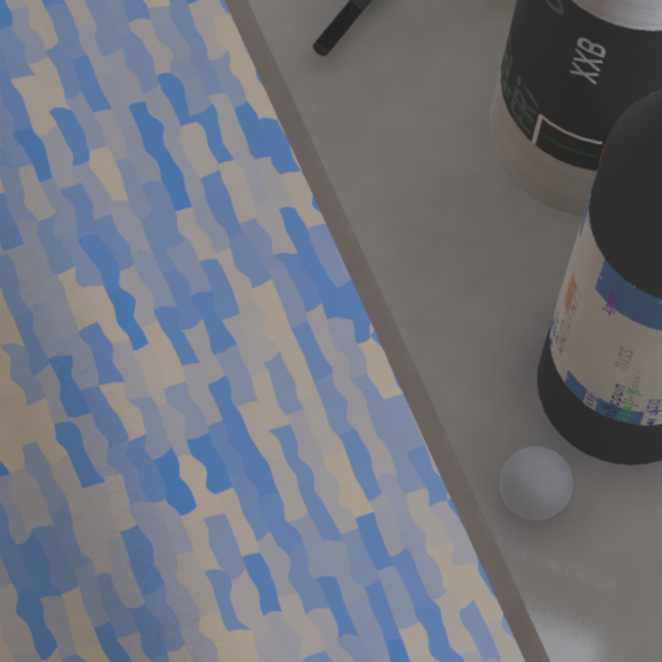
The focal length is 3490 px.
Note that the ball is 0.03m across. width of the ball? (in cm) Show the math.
Actual size = 3.0 cm (from the question)
There's nothing to calculate: the width is 3.0 cm.
